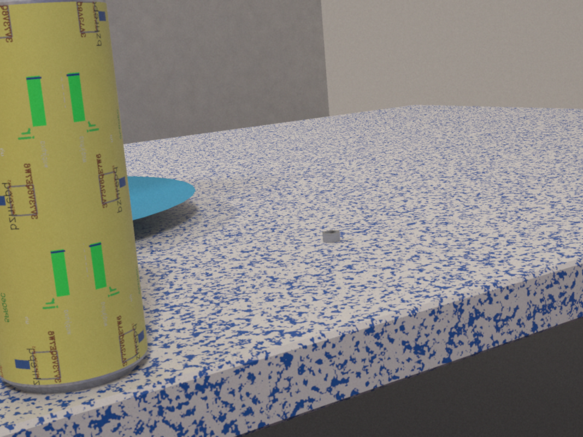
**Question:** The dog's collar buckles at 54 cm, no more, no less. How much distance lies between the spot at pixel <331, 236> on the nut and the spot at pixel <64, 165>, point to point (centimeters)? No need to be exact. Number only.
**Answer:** 23

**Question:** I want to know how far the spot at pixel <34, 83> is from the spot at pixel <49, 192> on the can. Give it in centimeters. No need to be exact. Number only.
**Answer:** 3

